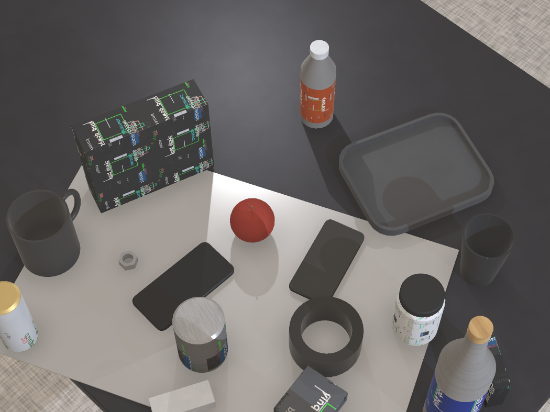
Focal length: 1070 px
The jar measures 0.07 meters across.
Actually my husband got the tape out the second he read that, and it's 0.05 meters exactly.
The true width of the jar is 0.05 meters.
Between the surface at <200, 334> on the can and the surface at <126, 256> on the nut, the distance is 0.18 meters.
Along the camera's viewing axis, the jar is 1.11 meters out.
